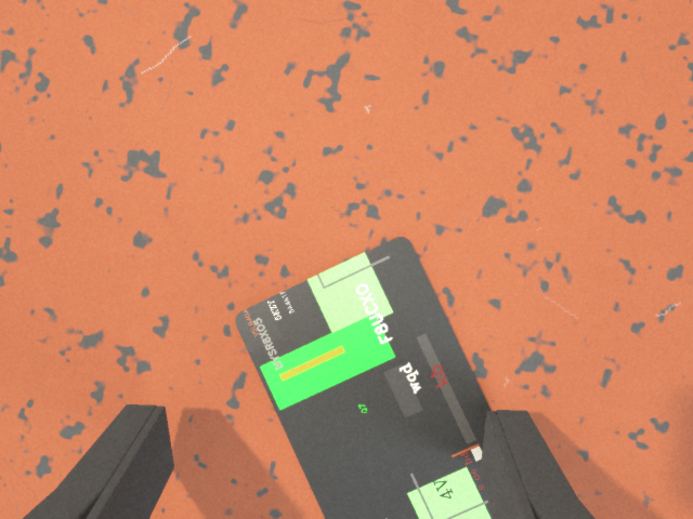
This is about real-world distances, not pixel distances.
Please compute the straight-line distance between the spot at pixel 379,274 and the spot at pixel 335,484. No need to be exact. approximately 6 centimeters
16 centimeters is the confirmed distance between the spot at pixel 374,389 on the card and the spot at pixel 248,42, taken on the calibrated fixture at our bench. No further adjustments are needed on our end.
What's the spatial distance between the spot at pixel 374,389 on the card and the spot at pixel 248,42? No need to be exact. 16 centimeters
